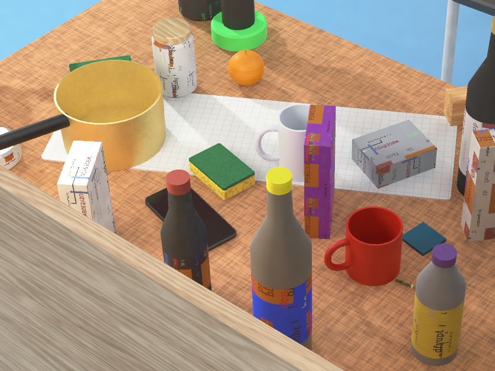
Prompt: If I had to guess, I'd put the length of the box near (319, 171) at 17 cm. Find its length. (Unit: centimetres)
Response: Roughly 20 cm.

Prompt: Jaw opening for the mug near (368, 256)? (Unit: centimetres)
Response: Roughly 9 cm.

